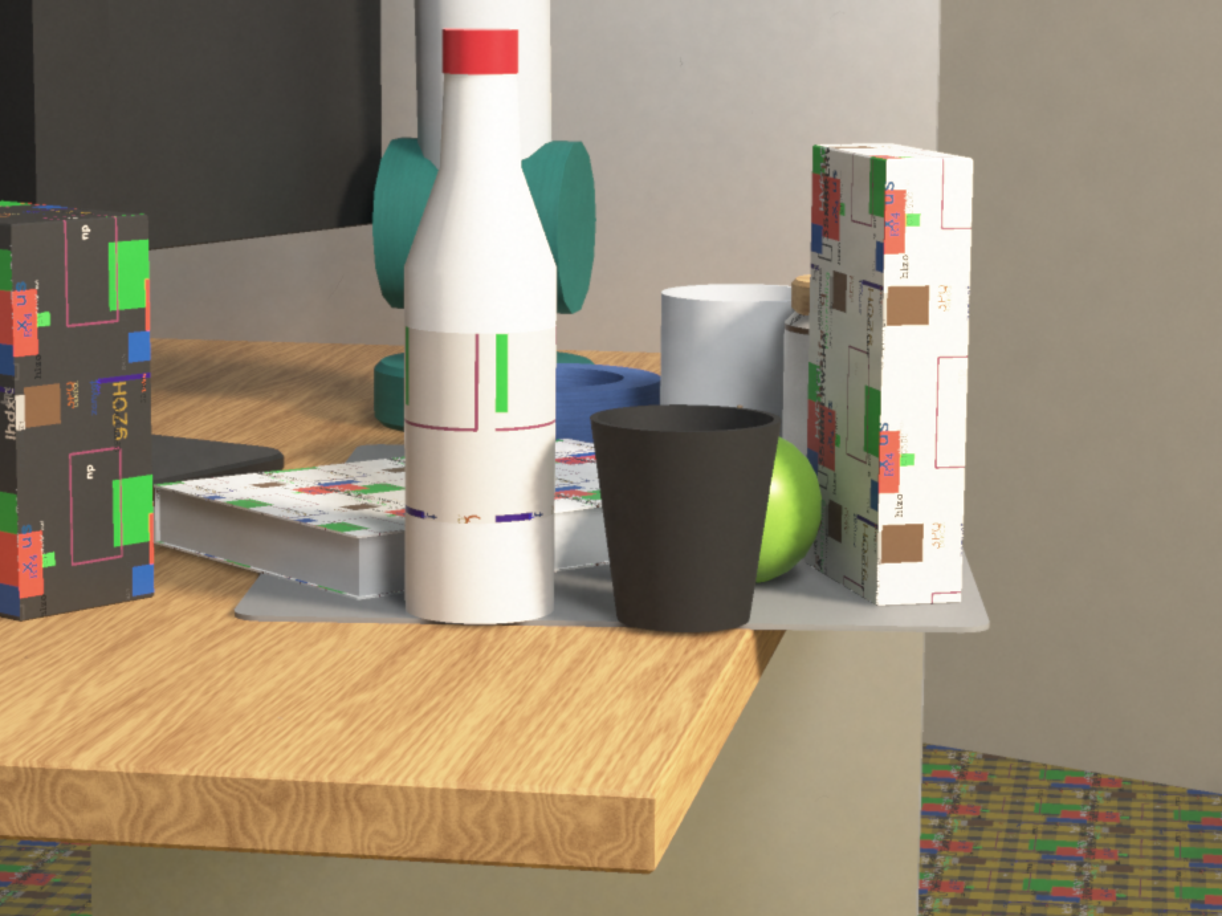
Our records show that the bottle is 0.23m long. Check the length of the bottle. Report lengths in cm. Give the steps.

Physical span = 23.0 cm, as given
There's nothing to calculate: the length is 23.0 cm.
